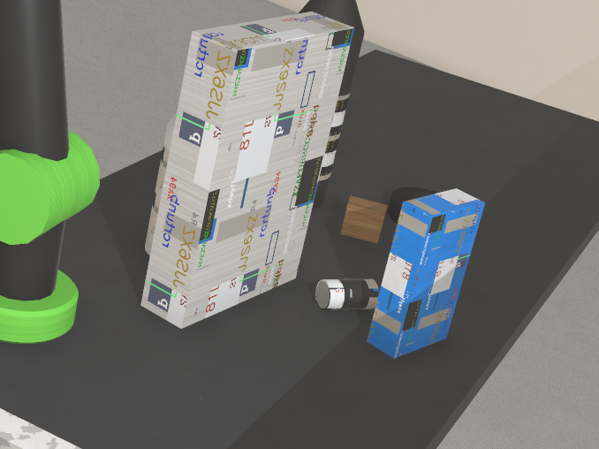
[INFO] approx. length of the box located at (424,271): 0.18 m
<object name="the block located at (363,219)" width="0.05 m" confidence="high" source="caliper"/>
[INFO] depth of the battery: 1.5 m
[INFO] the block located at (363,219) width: 0.05 m
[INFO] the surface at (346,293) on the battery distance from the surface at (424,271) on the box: 0.13 m
